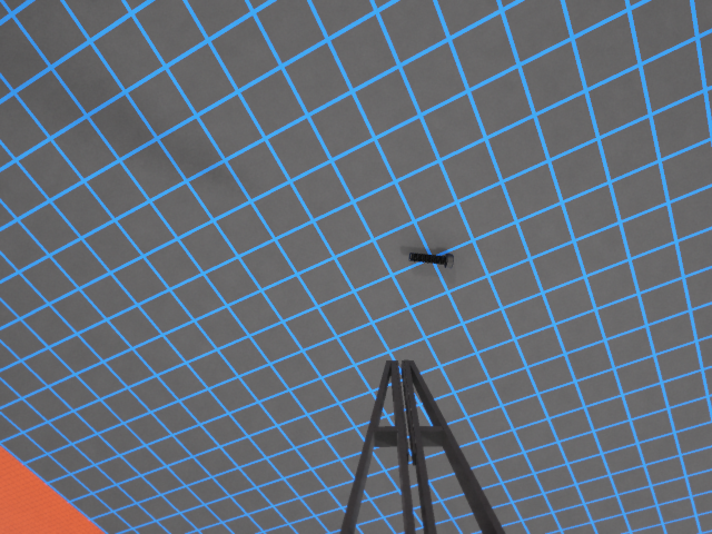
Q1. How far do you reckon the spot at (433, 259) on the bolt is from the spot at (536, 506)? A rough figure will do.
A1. Around 18 centimeters, point to point.

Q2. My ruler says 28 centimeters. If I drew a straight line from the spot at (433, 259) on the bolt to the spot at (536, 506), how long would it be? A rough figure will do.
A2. I get 28 centimeters.

